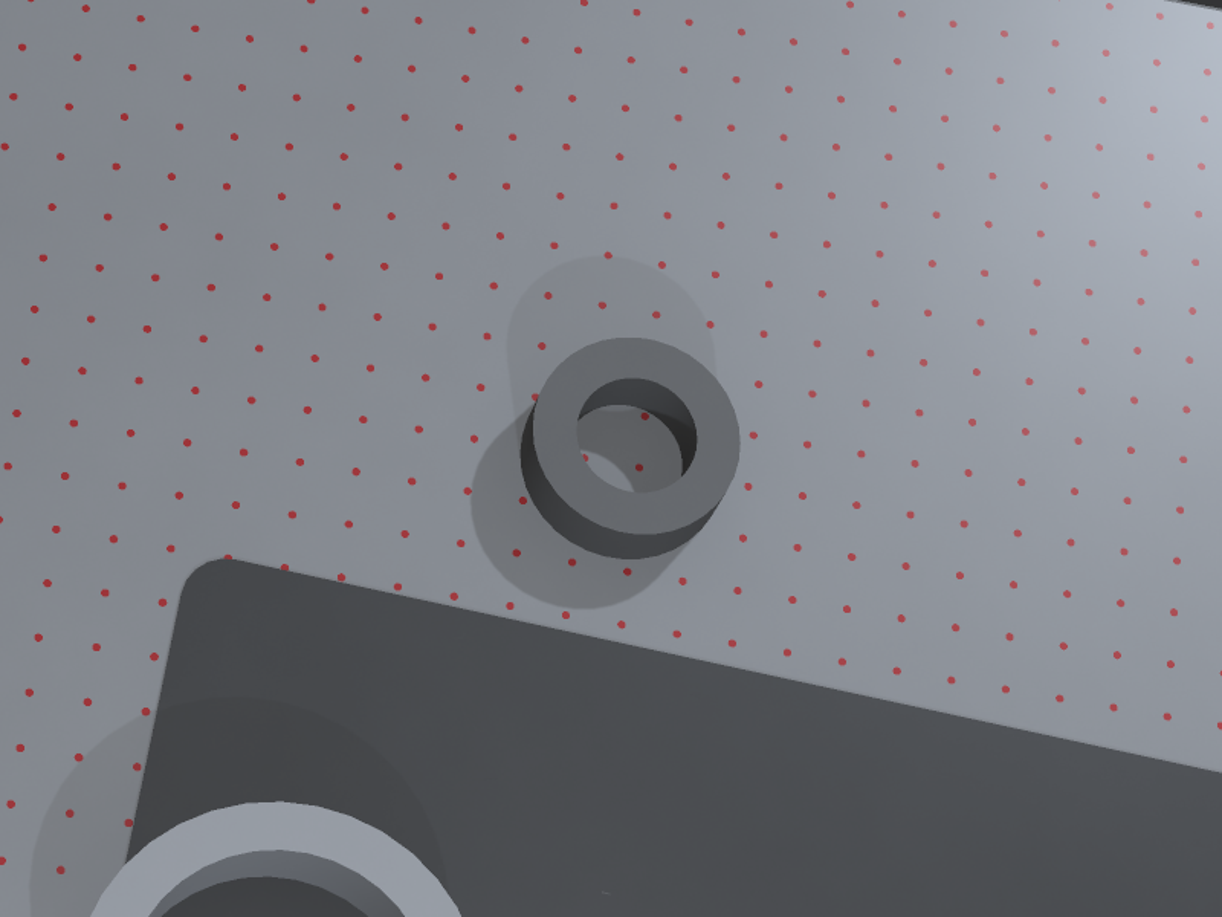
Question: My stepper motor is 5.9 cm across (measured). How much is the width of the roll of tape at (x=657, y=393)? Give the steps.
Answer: Depth ≈ 116.3 cm
Edge pixels: (537, 402), (723, 495)
Size in the image = √((723 - 537)² + (495 - 402)²) = 208 px
Focal length ≈ 4480 px
Real size = depth × size in the image / focal length = 116.3 × 208 / 4480 = 5.4 cm
